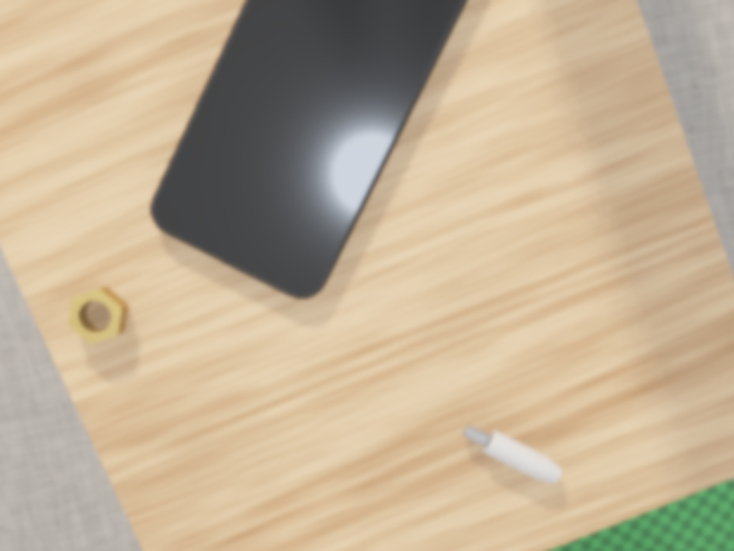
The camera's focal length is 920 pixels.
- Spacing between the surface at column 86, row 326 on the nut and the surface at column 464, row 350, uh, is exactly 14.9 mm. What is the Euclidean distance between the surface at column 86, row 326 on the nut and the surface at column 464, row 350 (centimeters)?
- That 14.9 mm doesn't fit this picture. I'd estimate 14.9 cm.
